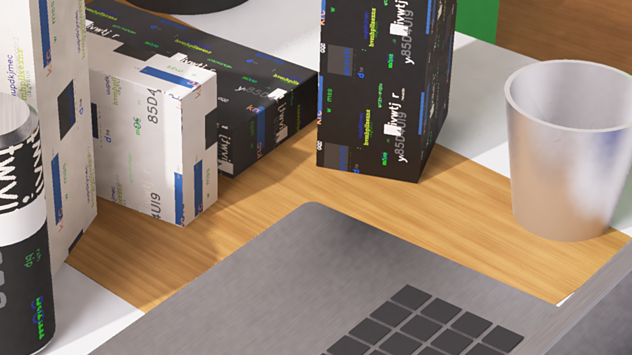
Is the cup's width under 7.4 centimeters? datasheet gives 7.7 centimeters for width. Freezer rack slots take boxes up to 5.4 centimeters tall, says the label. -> nope
